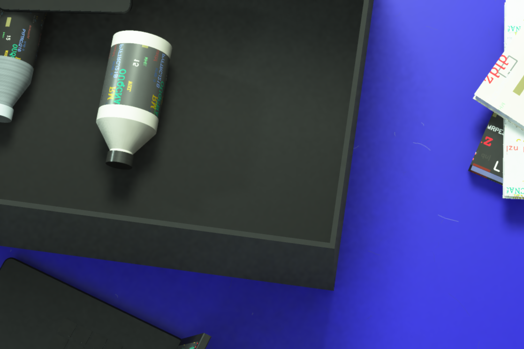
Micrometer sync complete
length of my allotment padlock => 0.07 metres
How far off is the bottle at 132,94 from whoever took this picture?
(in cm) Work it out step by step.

Physical span: about 15.6 cm
Edges: (118, 168), (144, 32)
Apparent span = sqrt((144 - 118)^2 + (168 - 32)^2) = 138 px
Focal length: about 1150 px
Depth = focal length * physical span / apparent span = 1150 * 15.6 / 138 = 130.0 cm
